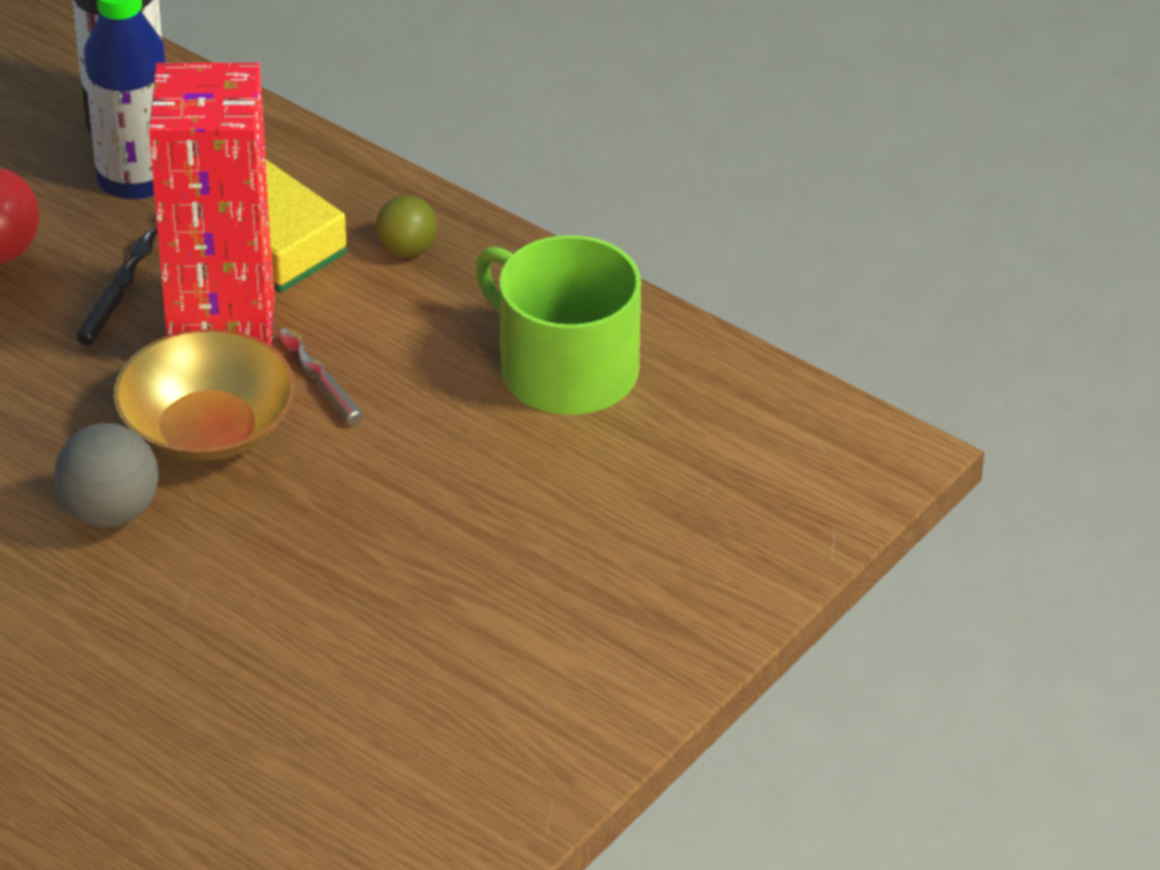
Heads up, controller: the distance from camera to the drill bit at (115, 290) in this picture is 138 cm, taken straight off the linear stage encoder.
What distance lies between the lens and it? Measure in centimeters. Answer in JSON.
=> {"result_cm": 138}
